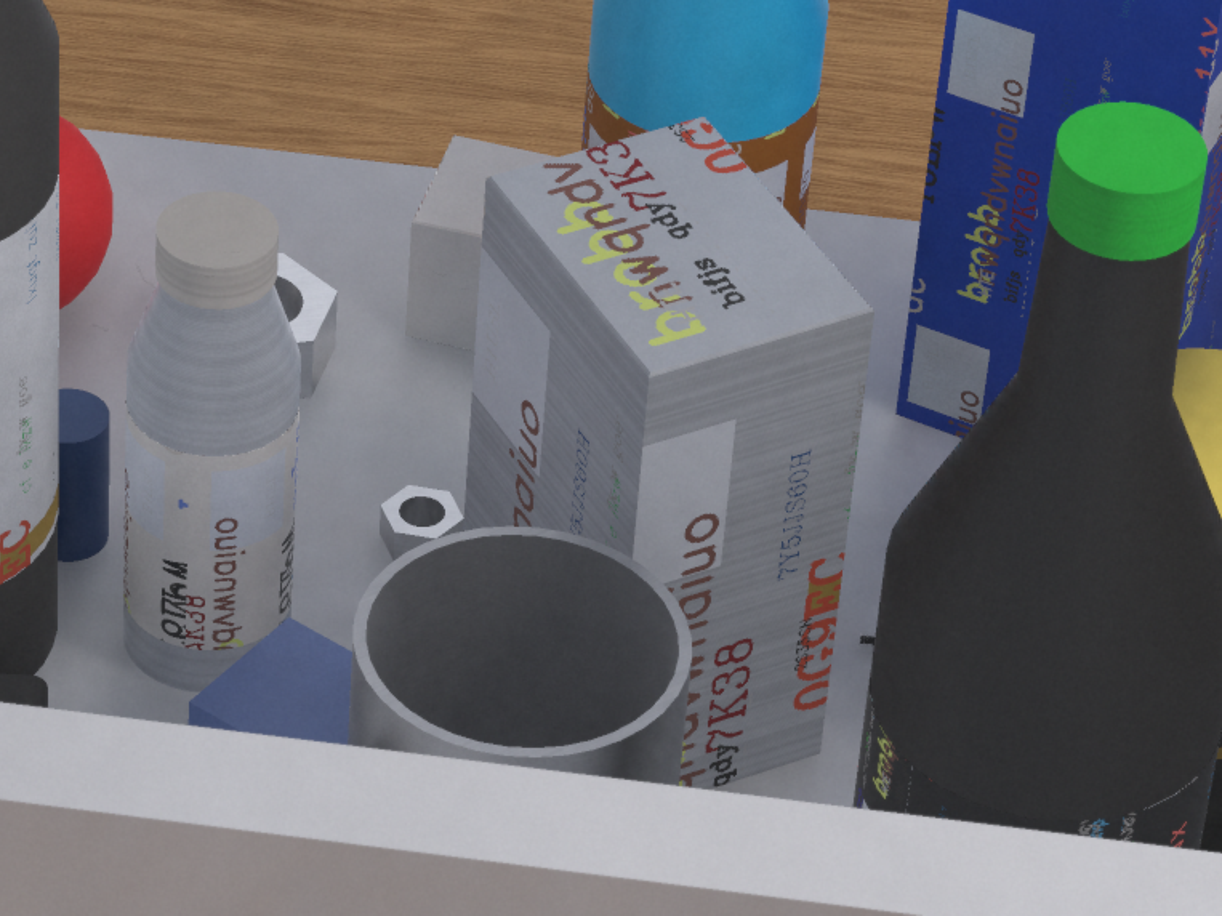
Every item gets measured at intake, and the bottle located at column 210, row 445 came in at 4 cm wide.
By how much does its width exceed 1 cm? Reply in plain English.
It works out to 3 cm.
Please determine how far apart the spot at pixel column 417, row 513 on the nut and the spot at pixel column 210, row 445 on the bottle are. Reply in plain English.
Going straight from the spot at pixel column 417, row 513 on the nut to the spot at pixel column 210, row 445 on the bottle covers 11 cm.
